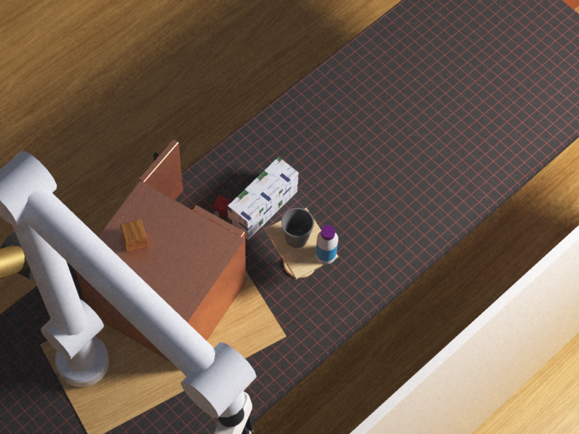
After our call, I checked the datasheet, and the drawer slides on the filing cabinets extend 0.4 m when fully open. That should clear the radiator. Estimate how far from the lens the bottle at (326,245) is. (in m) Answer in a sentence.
Measured from the camera, the bottle at (326,245) is 2.97 m away.
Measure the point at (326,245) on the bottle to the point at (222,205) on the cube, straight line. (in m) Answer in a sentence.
Between the point at (326,245) on the bottle and the point at (222,205) on the cube, the distance is 0.33 m.
